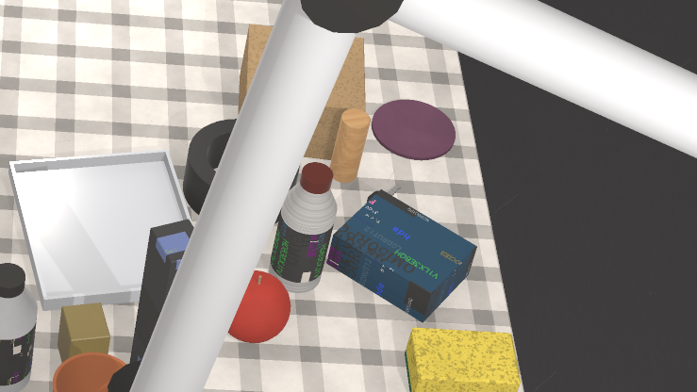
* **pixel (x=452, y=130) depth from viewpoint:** 2.16 metres
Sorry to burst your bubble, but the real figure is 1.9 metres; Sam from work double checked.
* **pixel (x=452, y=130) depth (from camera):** 1.9 metres
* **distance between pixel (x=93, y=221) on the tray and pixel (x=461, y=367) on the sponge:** 0.35 metres
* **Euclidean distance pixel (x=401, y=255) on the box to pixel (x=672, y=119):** 0.55 metres
